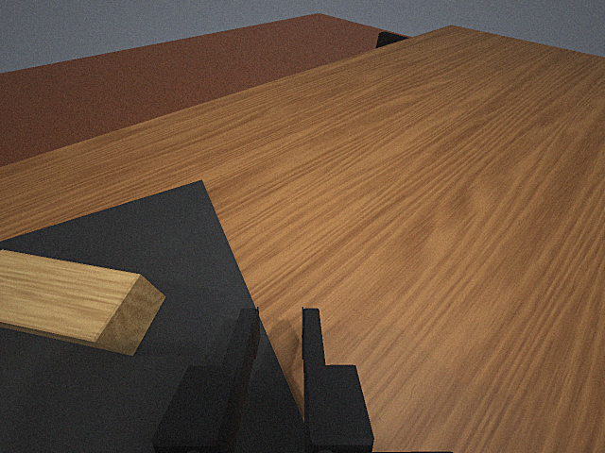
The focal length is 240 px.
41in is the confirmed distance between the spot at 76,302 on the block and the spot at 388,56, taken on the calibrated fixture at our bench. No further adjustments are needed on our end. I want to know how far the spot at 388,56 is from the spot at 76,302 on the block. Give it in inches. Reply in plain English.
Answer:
I get 41in.
